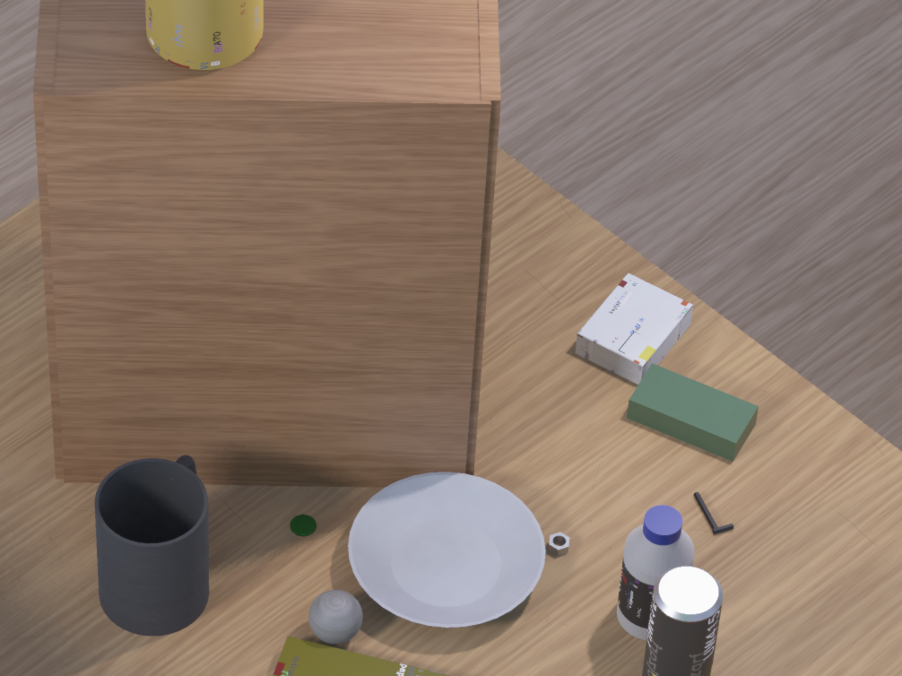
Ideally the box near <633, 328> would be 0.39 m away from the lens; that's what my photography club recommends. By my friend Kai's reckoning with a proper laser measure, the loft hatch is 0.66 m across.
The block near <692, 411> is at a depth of 3.18 m.
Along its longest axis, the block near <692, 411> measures 0.1 m.
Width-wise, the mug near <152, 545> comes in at 0.09 m.
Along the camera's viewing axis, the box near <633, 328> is 3.23 m out.
